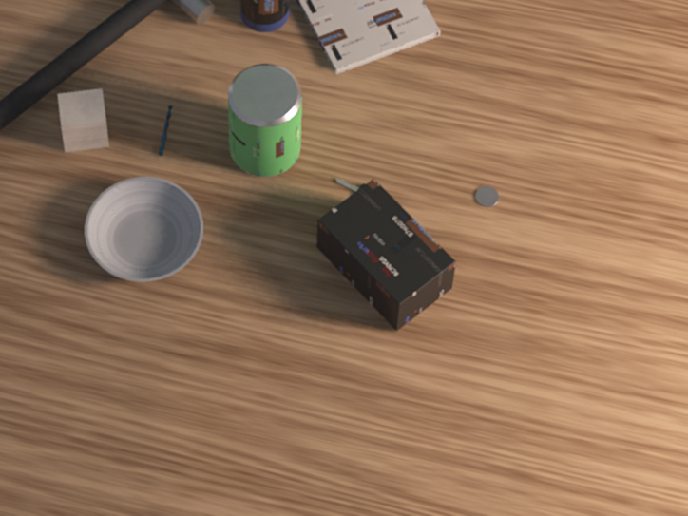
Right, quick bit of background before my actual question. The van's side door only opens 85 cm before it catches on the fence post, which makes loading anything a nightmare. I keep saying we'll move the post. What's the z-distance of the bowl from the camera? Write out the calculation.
Actual size ≈ 11.9 cm
Edges: (85, 229), (202, 229)
Size in the image = 202 - 85 = 117 px
Focal length ≈ 2310 px
Distance = focal length * actual size / size in the image = 2310 * 11.9 / 117 = 234.9 cm
